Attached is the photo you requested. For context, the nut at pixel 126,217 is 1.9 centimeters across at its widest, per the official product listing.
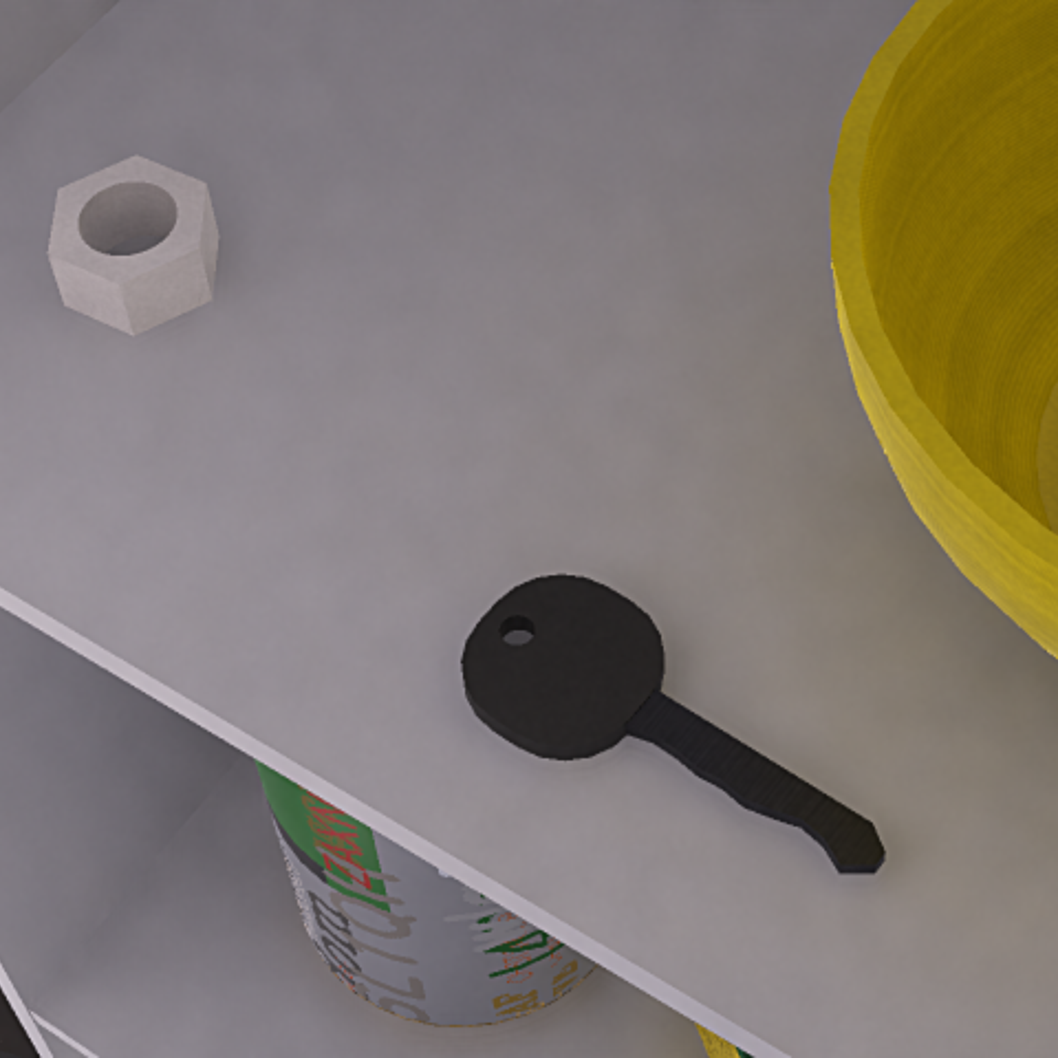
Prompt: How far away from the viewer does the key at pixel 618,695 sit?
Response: The key at pixel 618,695 is at a depth of 22.9 centimeters.

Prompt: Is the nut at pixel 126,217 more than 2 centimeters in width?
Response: No

